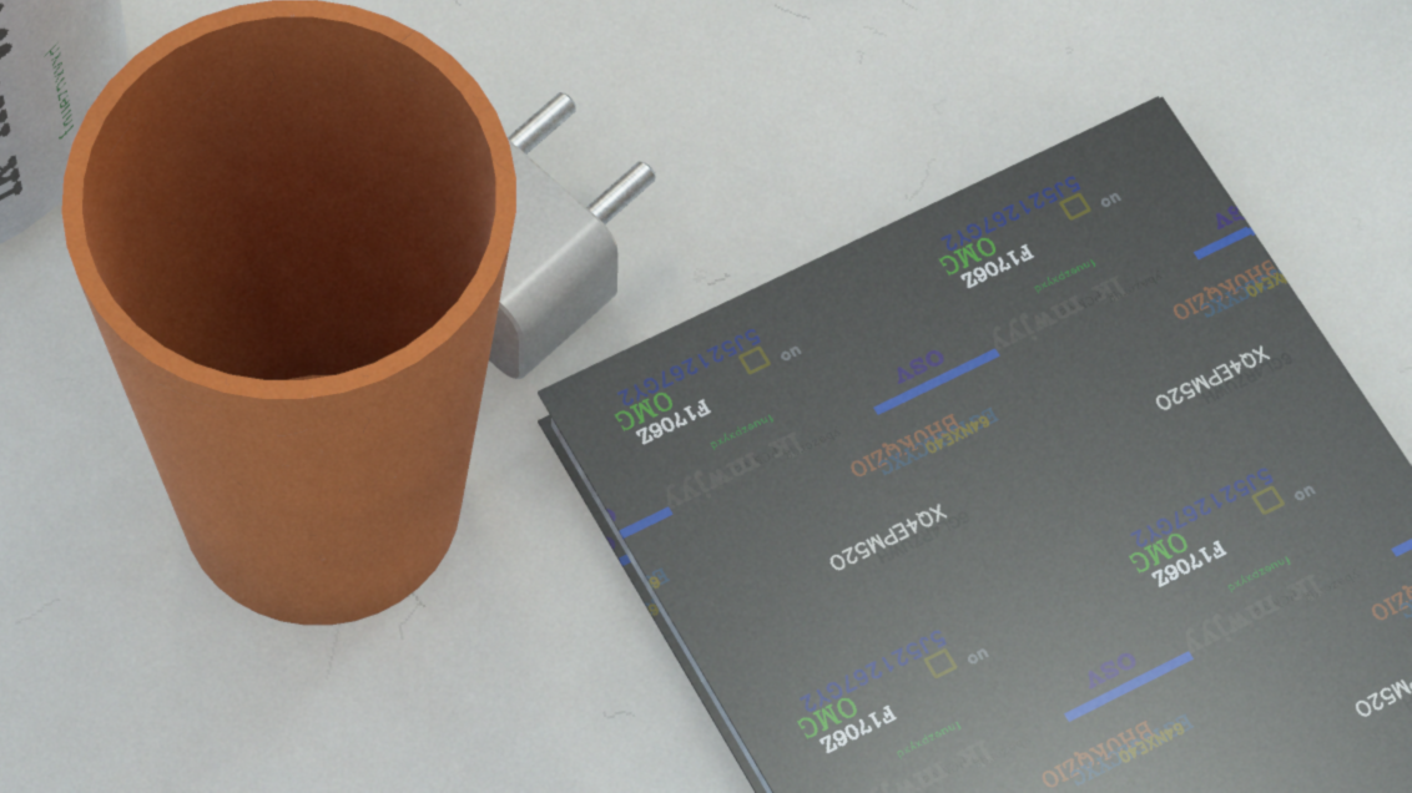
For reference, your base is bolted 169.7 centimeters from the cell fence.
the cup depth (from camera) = 79.8 centimeters.
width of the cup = 6.4 centimeters.
